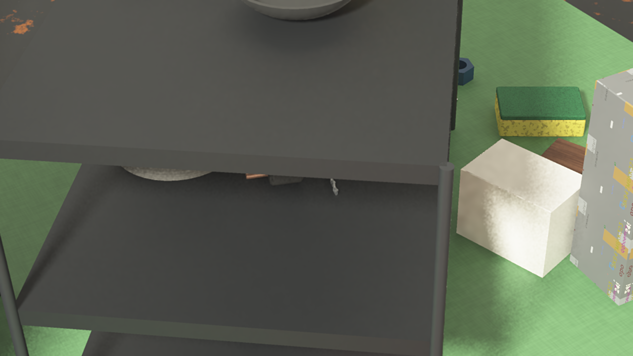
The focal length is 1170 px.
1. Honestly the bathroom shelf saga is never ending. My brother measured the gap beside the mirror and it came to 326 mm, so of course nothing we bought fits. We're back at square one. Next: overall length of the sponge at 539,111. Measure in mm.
92 mm
